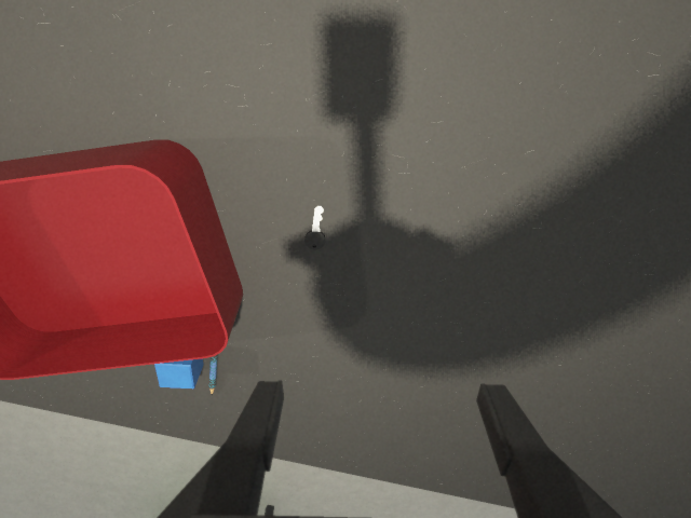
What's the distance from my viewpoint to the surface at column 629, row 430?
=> ~22.9 in
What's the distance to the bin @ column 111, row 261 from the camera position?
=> ~15.8 in
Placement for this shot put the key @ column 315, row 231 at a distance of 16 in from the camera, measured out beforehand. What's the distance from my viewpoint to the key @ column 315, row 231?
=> 16 in
